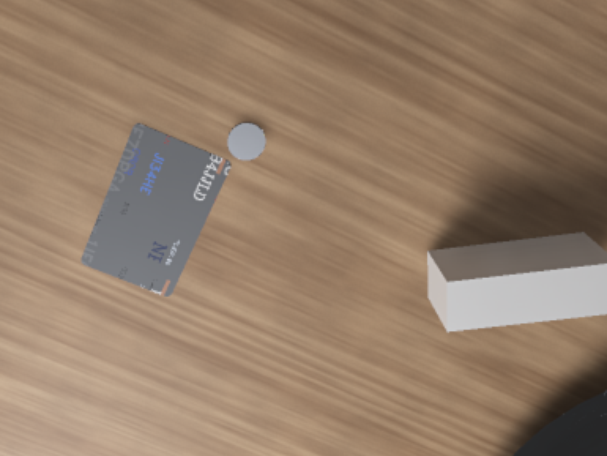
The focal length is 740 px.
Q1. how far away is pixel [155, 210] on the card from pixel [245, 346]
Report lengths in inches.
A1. 3.8 inches

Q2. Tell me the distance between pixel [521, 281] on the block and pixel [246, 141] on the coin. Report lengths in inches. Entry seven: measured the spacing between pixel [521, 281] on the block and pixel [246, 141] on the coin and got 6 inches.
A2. 6 inches

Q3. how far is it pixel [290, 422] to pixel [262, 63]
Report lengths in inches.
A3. 8.5 inches

